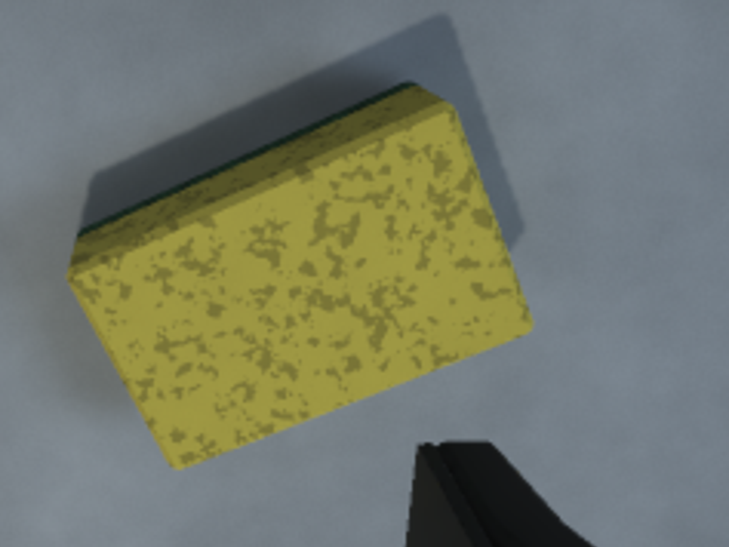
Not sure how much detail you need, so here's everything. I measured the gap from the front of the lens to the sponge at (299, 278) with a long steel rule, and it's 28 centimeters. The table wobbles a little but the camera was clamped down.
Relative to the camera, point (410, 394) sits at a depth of 35.6 centimeters.
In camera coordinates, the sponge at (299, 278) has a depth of 28 centimeters.
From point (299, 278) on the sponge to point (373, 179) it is 4 centimeters.
